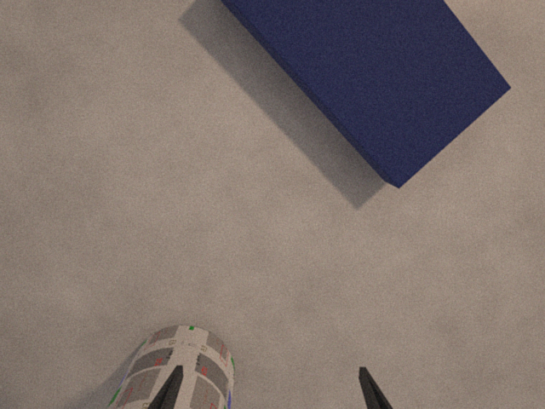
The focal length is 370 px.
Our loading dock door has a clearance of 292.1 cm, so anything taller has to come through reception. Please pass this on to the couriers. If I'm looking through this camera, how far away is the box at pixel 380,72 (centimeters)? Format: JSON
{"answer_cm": 20.8}
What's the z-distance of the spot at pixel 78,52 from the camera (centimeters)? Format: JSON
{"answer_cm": 23}
